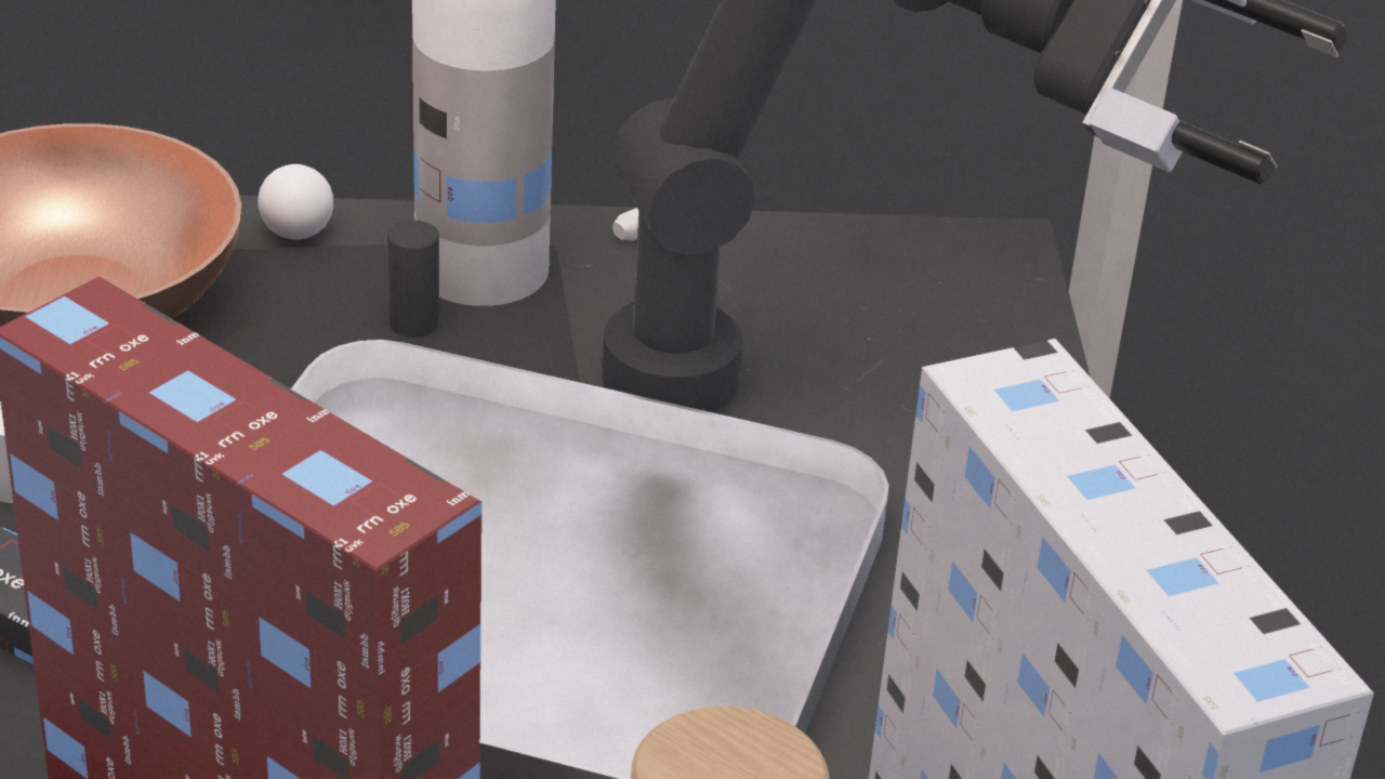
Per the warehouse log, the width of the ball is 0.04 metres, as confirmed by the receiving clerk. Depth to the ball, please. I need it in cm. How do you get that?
Physical span ≈ 4.0 cm (as stated)
Opposite edges: (269, 228), (322, 175)
Span in the image = √((322 − 269)² + (228 − 175)²) = 75 px
Focal length ≈ 2630 px
Distance = focal length × physical span ÷ span in the image = 2630 × 4.0 ÷ 75 = 140.3 cm
